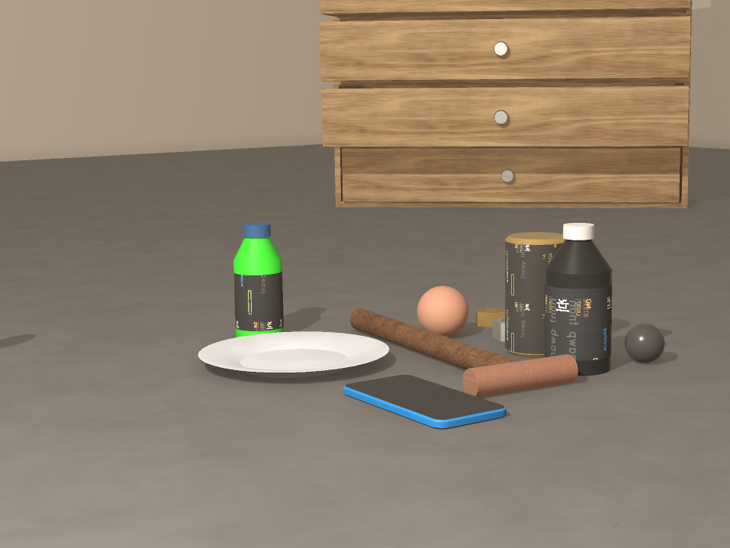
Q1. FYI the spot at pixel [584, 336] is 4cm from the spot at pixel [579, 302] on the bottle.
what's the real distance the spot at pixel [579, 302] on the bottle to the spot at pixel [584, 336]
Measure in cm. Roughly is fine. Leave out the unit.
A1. 4

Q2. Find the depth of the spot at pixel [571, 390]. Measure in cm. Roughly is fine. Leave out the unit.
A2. 146

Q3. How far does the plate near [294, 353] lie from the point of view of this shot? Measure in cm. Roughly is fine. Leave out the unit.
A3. 165

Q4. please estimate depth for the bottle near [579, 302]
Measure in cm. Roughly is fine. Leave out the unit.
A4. 151

